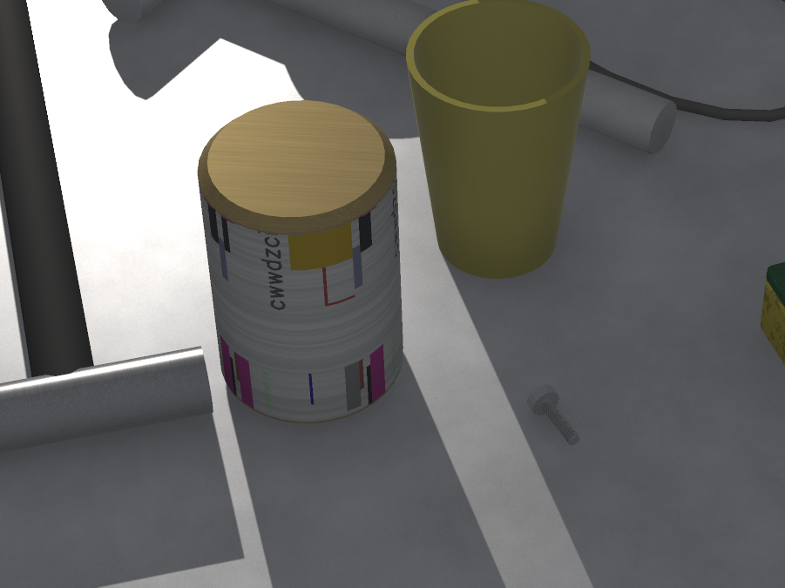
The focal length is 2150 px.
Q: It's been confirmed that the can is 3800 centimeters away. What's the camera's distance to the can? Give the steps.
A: 3800 centimeters can't be right, so I'll go by the picture.
Real size ≈ 7.3 cm
Endpoints: (209, 273), (399, 250)
Size in pixels = √((399 − 209)² + (273 − 250)²) = 191 px
Depth = focal length × real size / size in pixels = 2150 × 7.3 / 191 = 82.2 cm
